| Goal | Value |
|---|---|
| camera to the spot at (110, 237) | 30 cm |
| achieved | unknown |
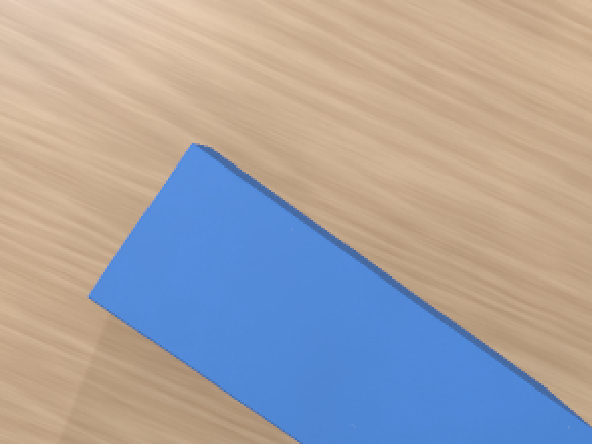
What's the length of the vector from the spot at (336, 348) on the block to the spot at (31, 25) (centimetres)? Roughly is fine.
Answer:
14 cm
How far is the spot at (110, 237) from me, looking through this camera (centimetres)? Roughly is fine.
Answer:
27 cm
